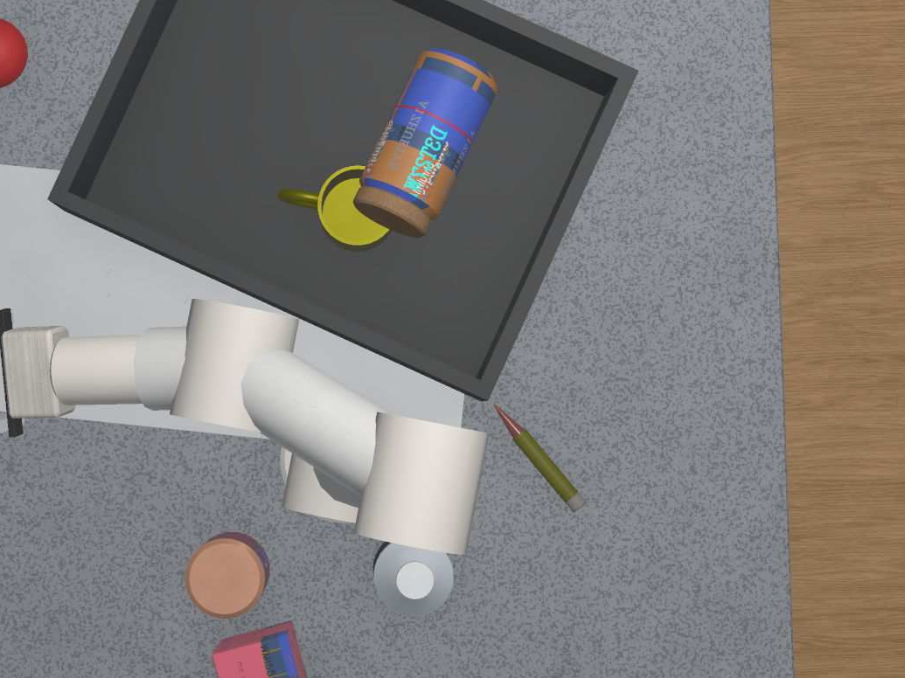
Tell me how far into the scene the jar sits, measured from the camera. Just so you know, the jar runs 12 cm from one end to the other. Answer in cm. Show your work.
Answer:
Real span = 12.0 cm (as stated)
Edge pixels: (384, 226), (466, 57)
Span in the image = sqrt((466 - 384)**2 + (226 - 57)**2) = 188 px
Focal length ~ 2480 px
Distance from the camera = focal length * real span / span in the image = 2480 * 12.0 / 188 = 158.3 cm
